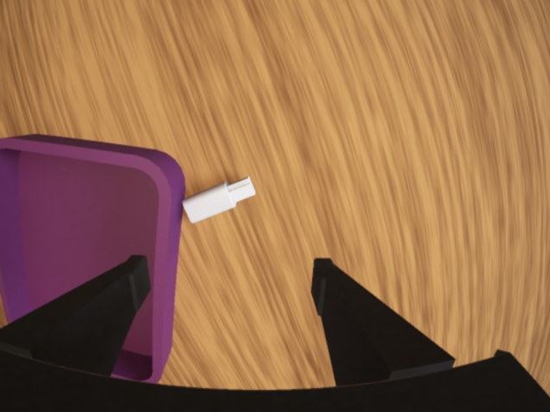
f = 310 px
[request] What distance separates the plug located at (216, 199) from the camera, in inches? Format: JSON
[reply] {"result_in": 7.9}
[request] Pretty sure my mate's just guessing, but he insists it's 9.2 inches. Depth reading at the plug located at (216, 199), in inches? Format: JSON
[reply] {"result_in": 7.9}
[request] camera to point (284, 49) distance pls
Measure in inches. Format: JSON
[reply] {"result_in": 7.5}
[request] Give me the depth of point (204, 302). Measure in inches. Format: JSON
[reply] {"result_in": 9.3}
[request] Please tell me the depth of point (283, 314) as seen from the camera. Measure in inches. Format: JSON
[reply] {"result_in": 9.5}
